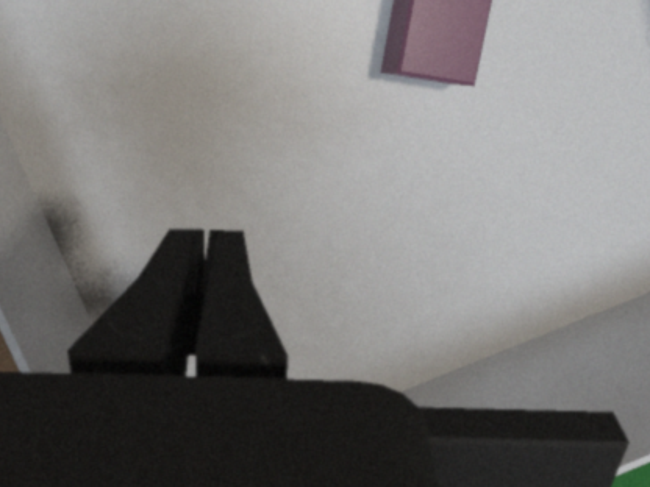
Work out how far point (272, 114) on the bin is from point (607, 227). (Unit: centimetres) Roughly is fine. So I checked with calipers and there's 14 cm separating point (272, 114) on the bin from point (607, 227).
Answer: 14 cm.
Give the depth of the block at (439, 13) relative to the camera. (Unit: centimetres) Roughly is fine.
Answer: About 24 cm.
